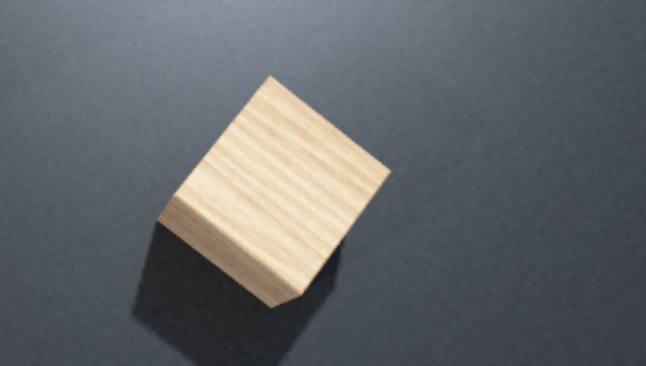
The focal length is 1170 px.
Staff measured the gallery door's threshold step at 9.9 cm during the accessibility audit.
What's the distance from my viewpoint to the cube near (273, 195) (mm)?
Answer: 260 mm from the camera.
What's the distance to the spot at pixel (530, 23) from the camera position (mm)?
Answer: The depth is 323 mm.
